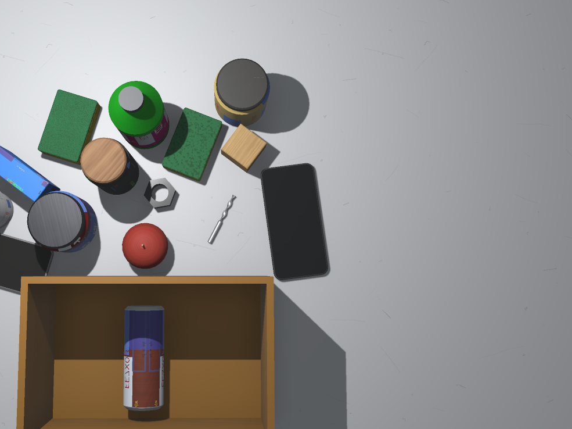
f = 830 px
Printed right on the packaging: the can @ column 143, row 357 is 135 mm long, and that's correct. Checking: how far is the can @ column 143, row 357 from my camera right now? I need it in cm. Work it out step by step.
Actual size ≈ 13.5 cm (from the question)
Endpoints: (143, 410), (144, 305)
Apparent size = √((144 - 143)² + (410 - 305)²) = 105 px
Distance from the camera = focal length × actual size / apparent size = 830 × 13.5 / 105 = 106.7 cm
